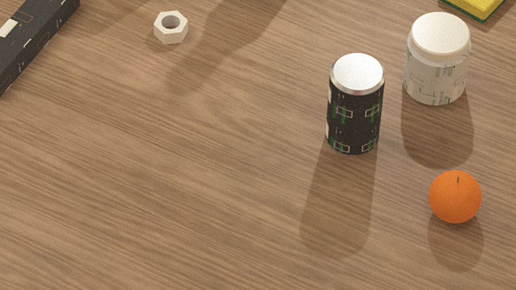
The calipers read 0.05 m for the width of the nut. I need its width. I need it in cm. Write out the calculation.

Physical size: about 5.0 cm (from the question)
There's nothing to calculate: the width is 5.0 cm.
